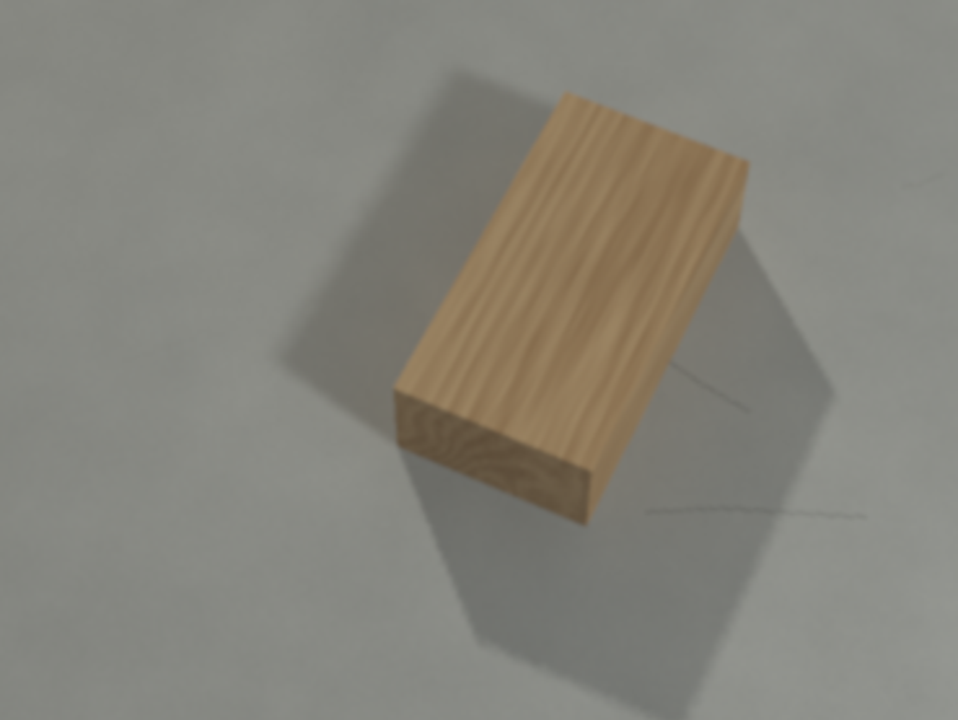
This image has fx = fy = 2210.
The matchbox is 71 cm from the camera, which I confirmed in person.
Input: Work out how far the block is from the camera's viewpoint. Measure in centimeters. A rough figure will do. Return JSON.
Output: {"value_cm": 36}
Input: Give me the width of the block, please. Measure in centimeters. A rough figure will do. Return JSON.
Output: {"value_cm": 4}
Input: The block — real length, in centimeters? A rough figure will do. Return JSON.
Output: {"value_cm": 7}
